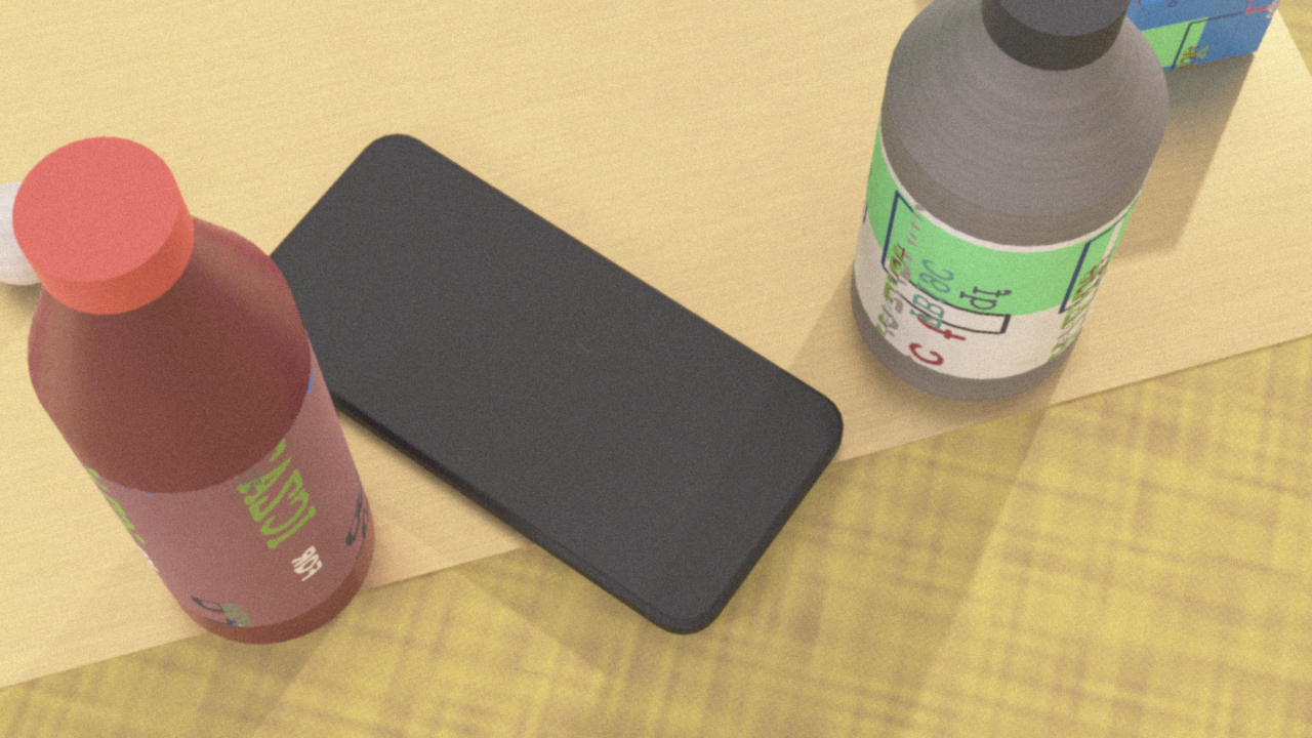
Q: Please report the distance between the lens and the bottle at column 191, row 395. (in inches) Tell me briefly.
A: Close to 15.5 in.
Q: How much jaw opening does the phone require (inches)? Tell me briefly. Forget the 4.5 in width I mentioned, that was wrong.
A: My estimate is 3 in.
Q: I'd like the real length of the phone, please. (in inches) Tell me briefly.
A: I'd put the phone at 6.2 in.
